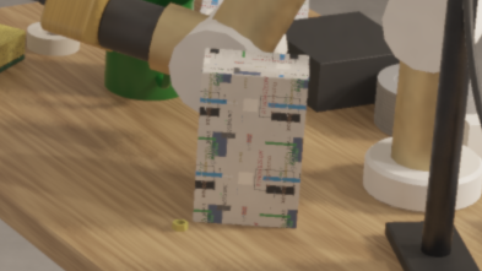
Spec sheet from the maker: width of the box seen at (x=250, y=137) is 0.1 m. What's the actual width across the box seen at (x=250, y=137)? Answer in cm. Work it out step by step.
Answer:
Real span = 10.0 cm (your figure)
There's nothing to calculate: the width is 10.0 cm.
